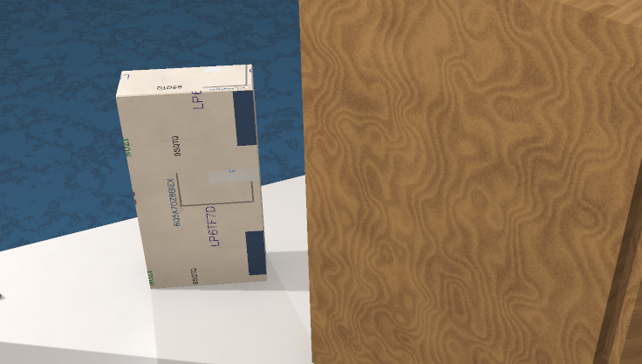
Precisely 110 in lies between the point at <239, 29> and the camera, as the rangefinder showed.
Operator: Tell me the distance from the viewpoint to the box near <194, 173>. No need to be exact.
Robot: 23 in
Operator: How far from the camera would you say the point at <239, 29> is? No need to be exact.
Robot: 110 in
